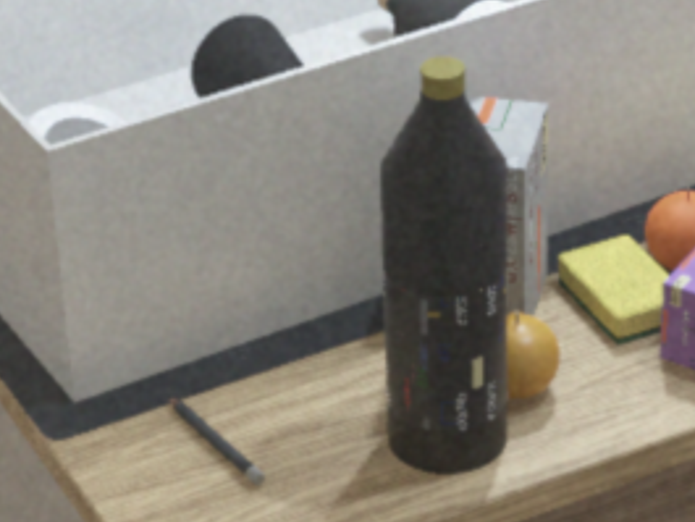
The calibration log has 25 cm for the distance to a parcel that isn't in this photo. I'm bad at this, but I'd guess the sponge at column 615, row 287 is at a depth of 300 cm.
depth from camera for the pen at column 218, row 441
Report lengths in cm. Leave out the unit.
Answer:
205
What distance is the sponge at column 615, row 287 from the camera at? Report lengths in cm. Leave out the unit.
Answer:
217
